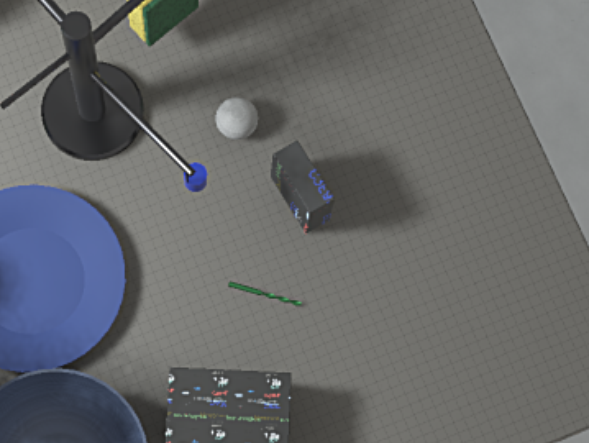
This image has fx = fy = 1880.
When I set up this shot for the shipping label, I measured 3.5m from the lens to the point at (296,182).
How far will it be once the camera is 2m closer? 1.5m
